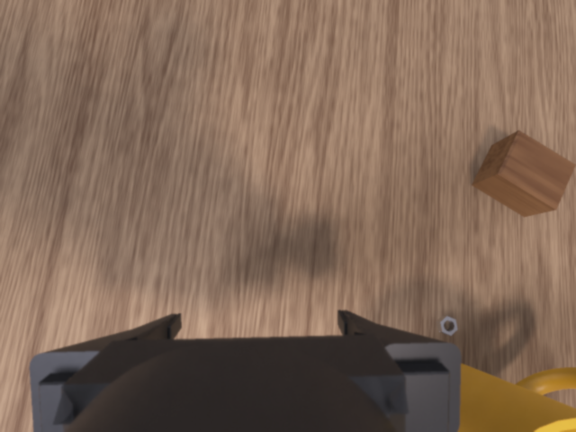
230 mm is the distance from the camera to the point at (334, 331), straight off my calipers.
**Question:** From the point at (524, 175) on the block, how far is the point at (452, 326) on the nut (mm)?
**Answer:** approx. 106 mm

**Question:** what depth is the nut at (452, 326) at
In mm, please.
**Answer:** approx. 235 mm

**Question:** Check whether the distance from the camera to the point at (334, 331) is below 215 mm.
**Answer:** nope

